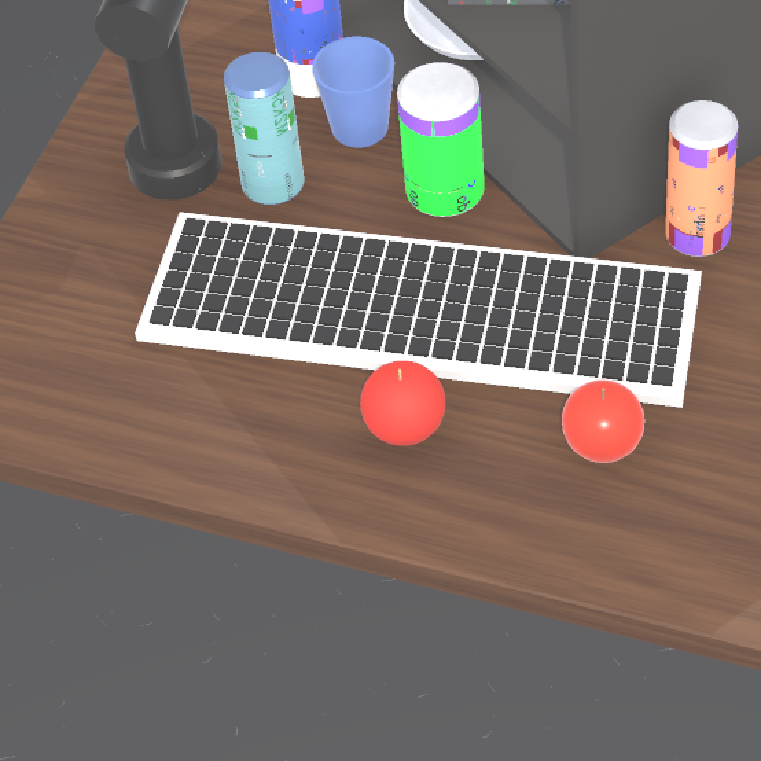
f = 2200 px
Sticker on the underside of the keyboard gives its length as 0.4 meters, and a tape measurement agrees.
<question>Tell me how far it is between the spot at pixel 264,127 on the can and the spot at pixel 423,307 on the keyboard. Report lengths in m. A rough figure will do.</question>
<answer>about 0.2 meters</answer>
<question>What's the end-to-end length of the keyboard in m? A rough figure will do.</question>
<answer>0.4 meters</answer>
